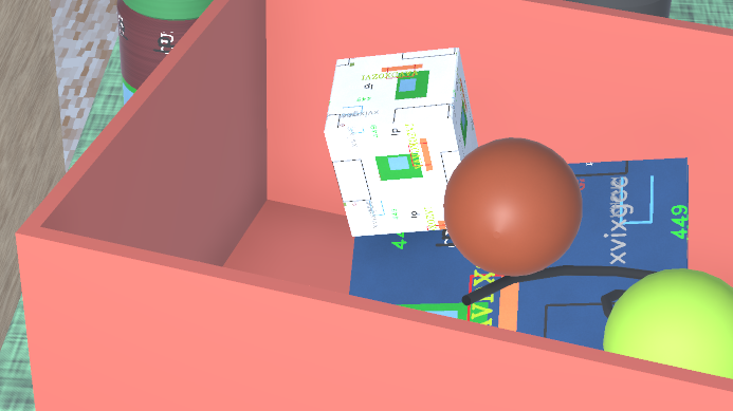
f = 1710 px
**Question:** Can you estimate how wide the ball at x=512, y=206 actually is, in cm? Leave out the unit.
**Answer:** 6.5

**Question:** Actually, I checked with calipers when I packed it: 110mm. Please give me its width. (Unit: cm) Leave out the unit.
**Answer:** 11

